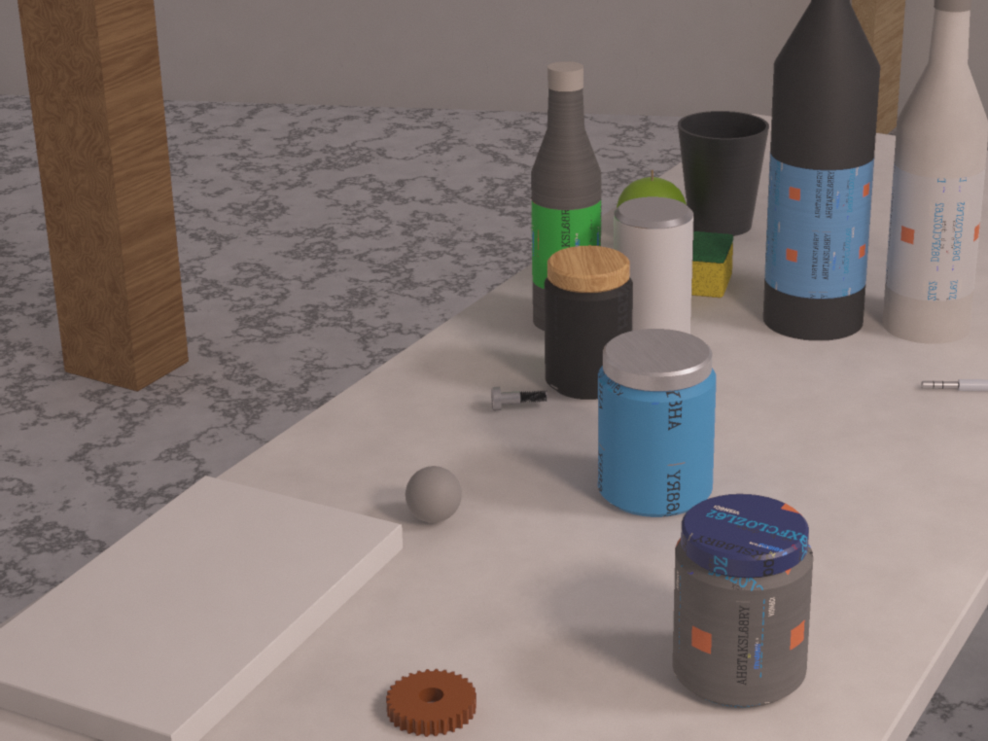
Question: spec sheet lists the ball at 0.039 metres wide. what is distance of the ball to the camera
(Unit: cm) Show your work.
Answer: Real size = 3.9 cm, as given
Edges: (405, 494), (461, 494)
Apparent size = 461 − 405 = 56 px
Focal length ≈ 1820 px
Distance = focal length × real size / apparent size = 1820 × 3.9 / 56 = 126.8 cm
